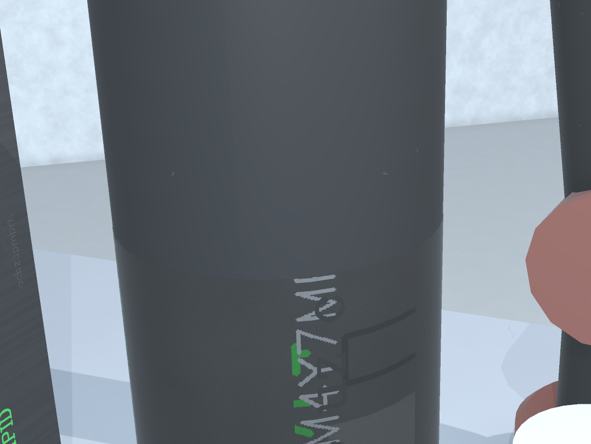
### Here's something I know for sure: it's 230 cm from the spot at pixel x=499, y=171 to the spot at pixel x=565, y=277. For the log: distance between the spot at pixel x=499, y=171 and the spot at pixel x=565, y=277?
230 cm

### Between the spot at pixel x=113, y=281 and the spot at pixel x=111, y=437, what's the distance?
Approx. 13 cm

